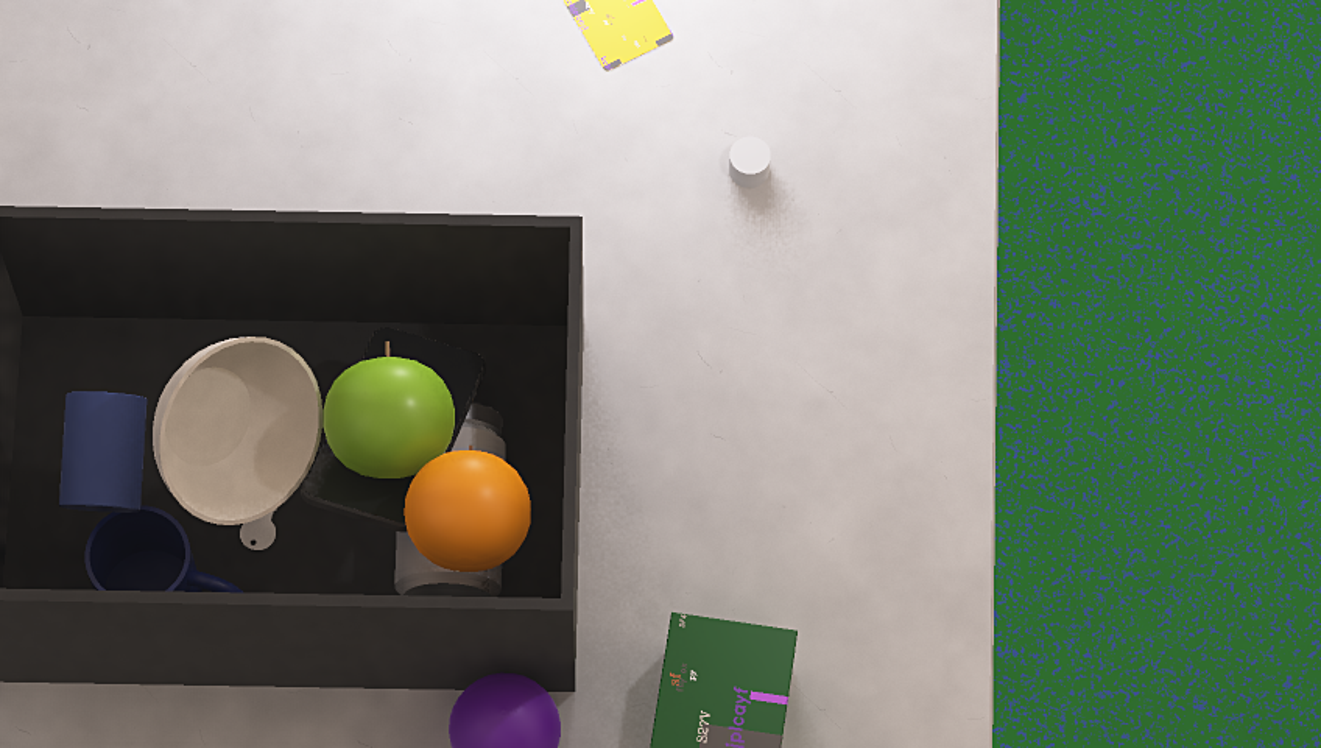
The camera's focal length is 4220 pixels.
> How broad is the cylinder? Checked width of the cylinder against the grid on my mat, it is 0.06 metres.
0.06 metres
